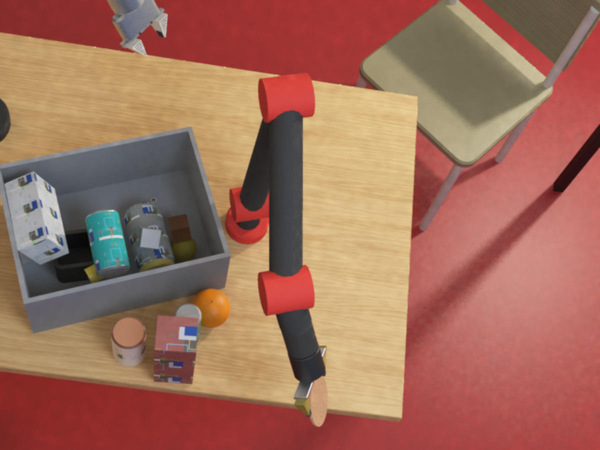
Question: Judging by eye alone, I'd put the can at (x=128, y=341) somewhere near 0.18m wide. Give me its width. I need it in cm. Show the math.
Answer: Distance ≈ 193.3 cm
Opposite edges: (112, 341), (145, 341)
Apparent size = 145 − 112 = 33 px
Focal length ≈ 1010 px
Actual size = distance × apparent size ÷ focal length = 193.3 × 33 ÷ 1010 = 6.3 cm
